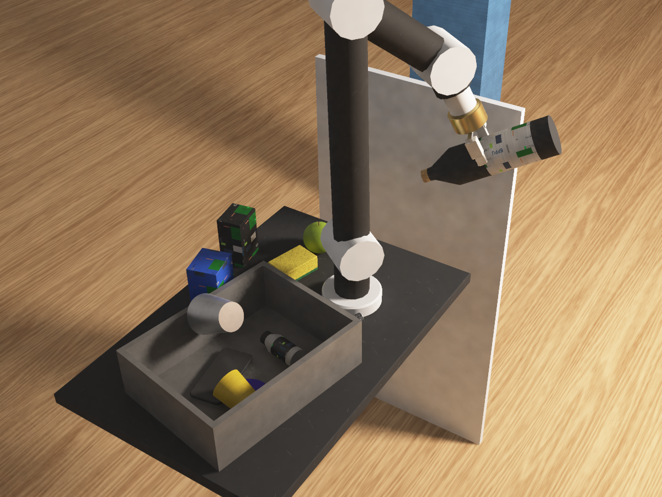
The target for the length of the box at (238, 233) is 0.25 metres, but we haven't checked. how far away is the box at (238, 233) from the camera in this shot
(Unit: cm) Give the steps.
Real size ~ 15.5 cm
Edges: (235, 203), (240, 267)
Apparent size = sqrt((240 - 235)**2 + (267 - 203)**2) = 64 px
Focal length ~ 880 px
Depth = focal length * real size / apparent size = 880 * 15.5 / 64 = 213.1 cm
